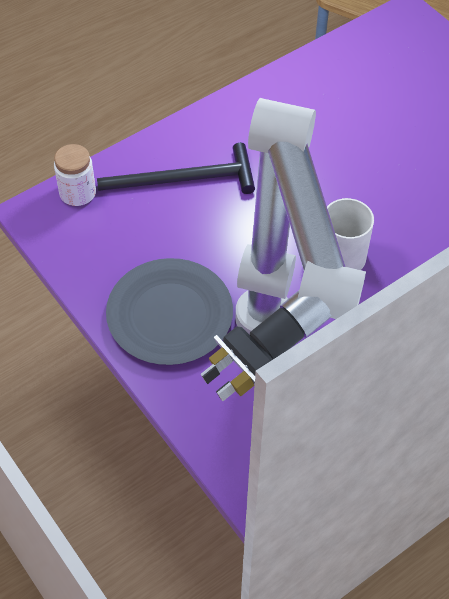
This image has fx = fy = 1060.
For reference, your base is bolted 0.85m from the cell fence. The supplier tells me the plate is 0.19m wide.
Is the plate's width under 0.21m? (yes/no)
yes

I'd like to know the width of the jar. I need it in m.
The width of the jar is 0.06m.

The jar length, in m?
Along its longest axis, the jar measures 0.1m.

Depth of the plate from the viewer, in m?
The camera is separated from the plate by 1.6m.

